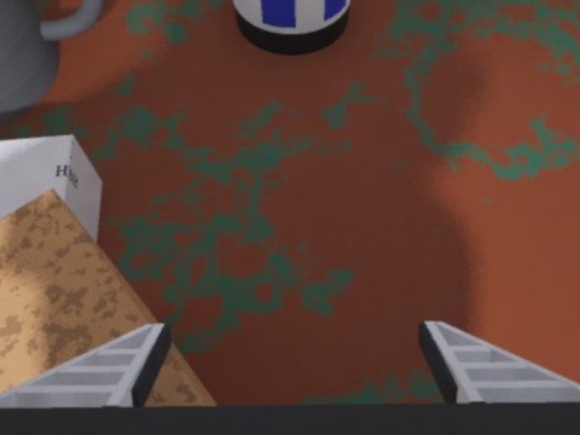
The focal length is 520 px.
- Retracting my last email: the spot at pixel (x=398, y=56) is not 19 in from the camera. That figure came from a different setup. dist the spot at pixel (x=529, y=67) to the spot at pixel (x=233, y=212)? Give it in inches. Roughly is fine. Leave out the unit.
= 7
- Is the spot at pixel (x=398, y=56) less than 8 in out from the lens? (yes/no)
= No
